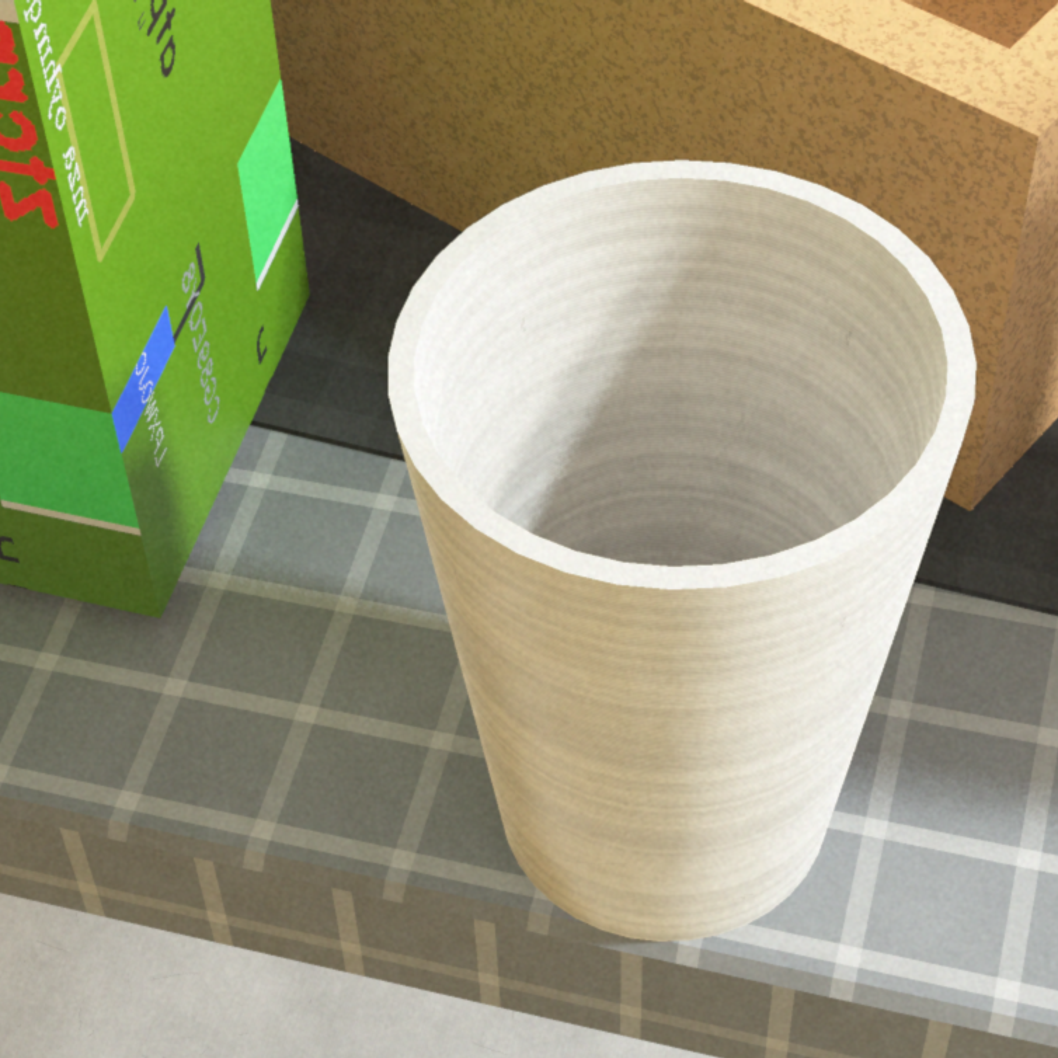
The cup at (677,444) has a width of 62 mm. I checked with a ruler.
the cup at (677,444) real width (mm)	62
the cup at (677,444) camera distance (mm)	330
